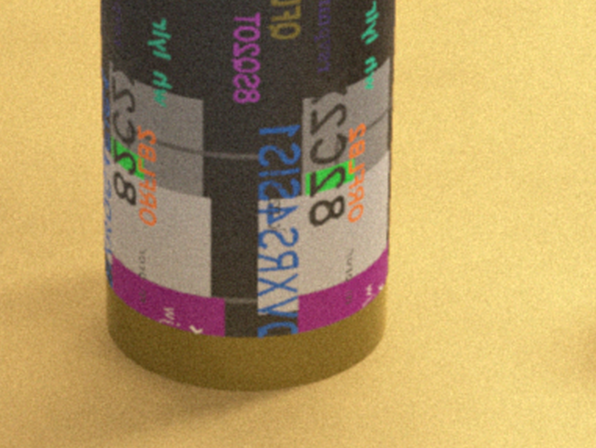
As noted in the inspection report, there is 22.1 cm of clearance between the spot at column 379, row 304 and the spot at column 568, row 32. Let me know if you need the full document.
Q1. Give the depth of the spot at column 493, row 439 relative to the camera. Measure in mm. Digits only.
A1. 1009

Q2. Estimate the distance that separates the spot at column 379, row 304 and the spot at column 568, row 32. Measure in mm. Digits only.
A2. 221

